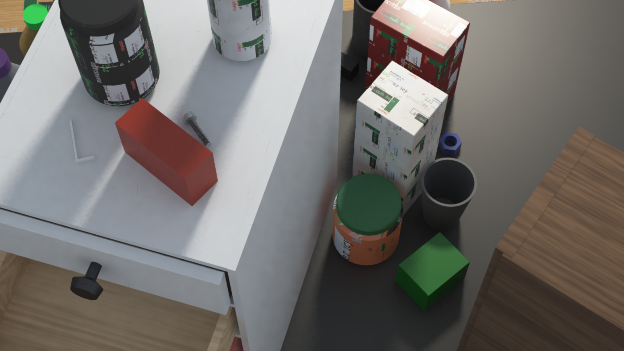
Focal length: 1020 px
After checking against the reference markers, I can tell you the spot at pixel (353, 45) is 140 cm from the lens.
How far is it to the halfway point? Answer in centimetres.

Going by the figure you gave, it's 70 cm.

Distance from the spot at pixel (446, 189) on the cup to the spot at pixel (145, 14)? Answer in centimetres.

56.7 cm

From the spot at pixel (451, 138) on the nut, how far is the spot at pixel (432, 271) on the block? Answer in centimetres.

It comes to 21.4 cm.

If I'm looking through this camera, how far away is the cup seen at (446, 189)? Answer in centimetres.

That's 126.8 cm.

